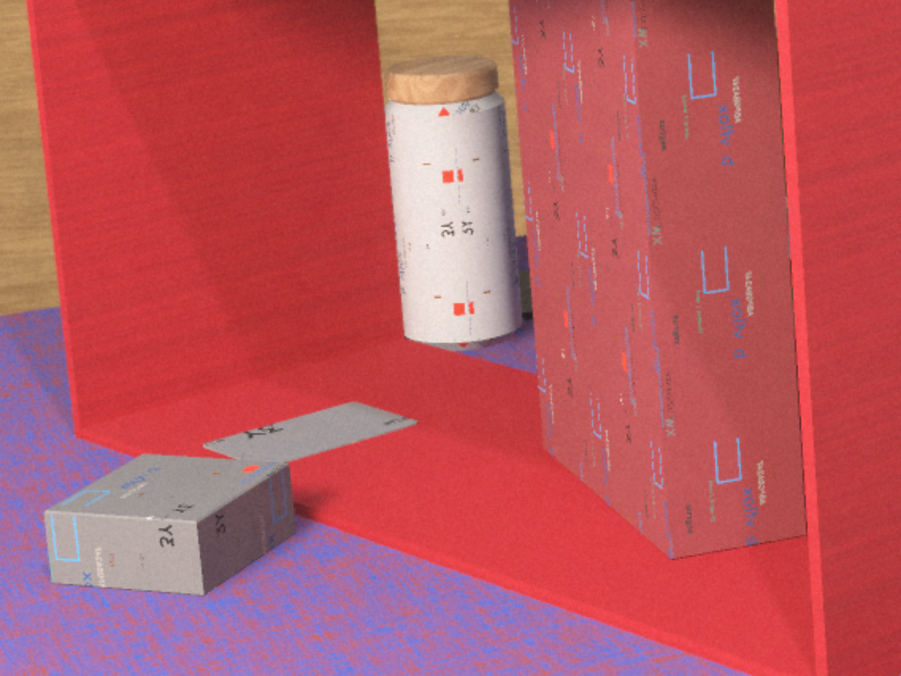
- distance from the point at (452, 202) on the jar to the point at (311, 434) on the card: 0.17m
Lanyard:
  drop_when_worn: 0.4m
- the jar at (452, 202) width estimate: 0.06m
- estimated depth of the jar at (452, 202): 1.64m
